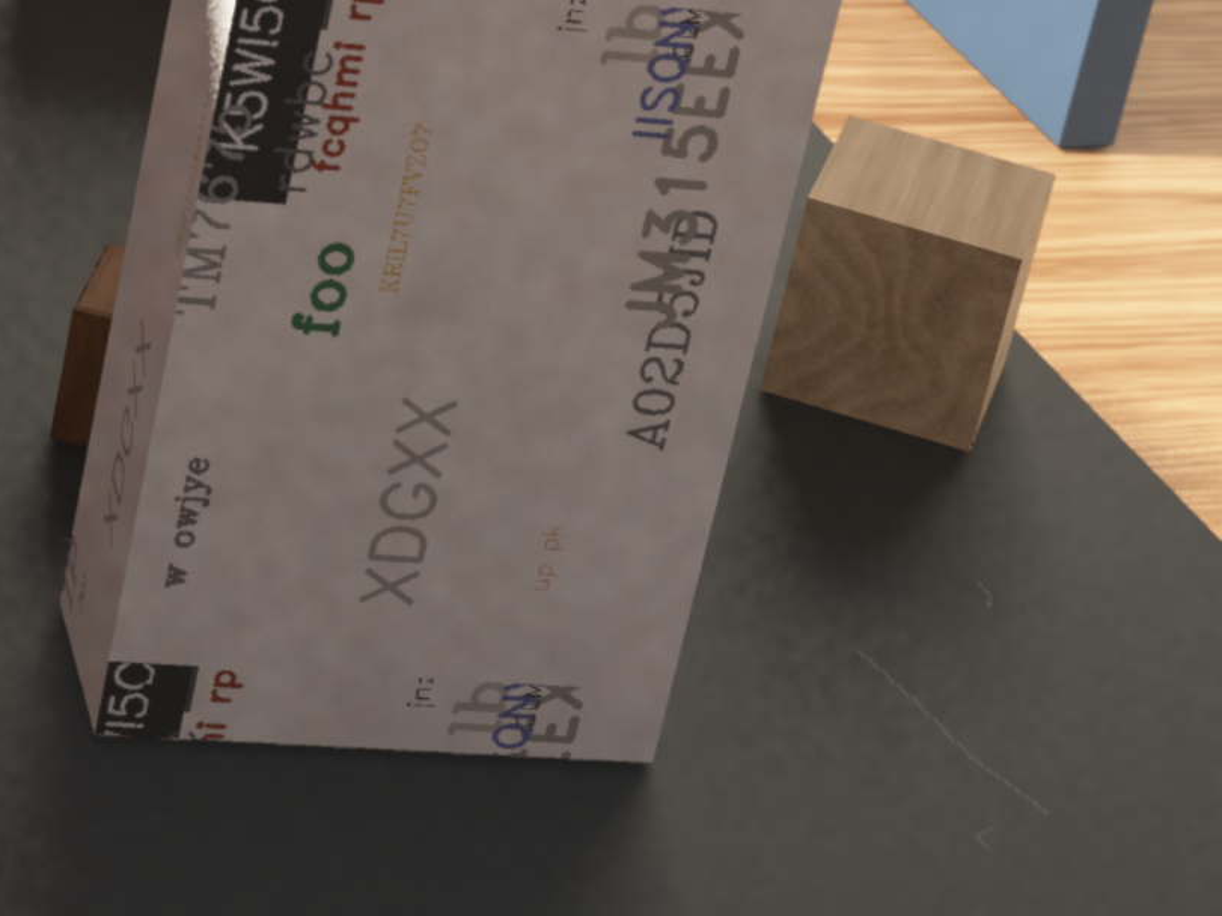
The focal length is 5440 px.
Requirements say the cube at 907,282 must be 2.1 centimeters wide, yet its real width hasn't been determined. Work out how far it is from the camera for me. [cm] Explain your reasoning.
Actual size ≈ 4.0 cm
Opposite edges: (794, 250), (1017, 314)
Size in the image = sqrt((1017 - 794)^2 + (314 - 250)^2) = 232 px
Distance = focal length * actual size / size in the image = 5440 * 4.0 / 232 = 93.8 cm
